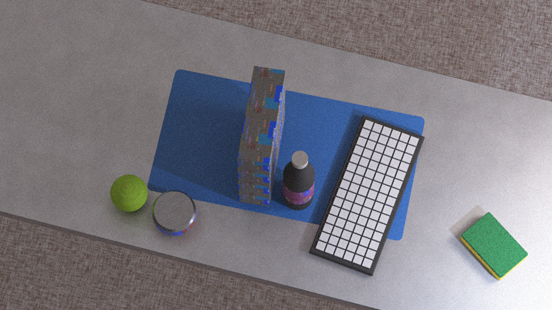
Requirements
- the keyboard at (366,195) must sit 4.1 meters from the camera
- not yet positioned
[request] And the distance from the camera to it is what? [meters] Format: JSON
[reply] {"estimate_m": 3.44}
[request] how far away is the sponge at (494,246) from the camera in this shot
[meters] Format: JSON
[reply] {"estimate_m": 3.4}
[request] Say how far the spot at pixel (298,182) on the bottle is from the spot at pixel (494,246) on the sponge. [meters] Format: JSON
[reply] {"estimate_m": 0.41}
